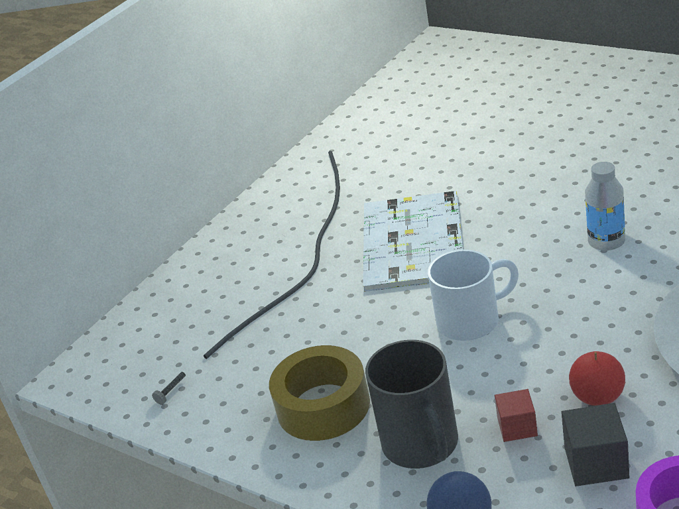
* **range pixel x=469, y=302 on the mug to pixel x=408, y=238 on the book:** 23.9 cm
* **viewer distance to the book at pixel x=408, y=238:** 160.6 cm
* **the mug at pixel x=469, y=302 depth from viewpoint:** 139 cm
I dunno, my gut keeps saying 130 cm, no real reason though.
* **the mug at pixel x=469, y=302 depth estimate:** 139 cm
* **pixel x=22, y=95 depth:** 140.4 cm
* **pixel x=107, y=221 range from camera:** 157.2 cm
